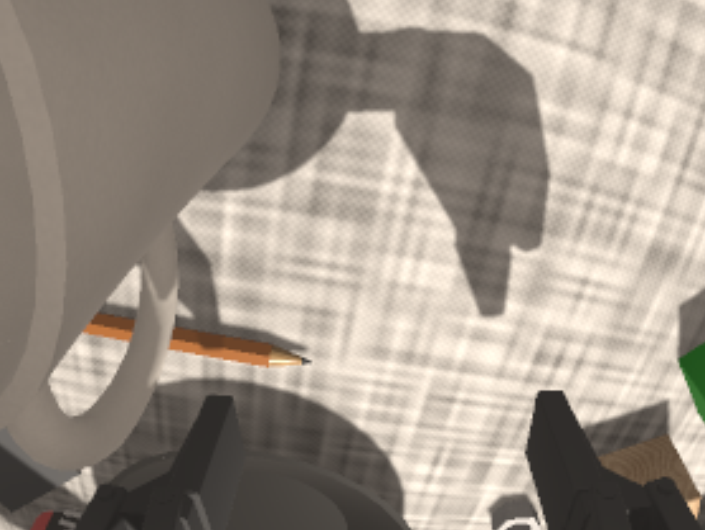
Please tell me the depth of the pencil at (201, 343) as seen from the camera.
16.8 cm
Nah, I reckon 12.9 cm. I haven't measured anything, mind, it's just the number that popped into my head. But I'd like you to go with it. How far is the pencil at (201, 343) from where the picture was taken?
16.8 cm
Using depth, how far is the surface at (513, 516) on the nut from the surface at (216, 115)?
19.7 cm
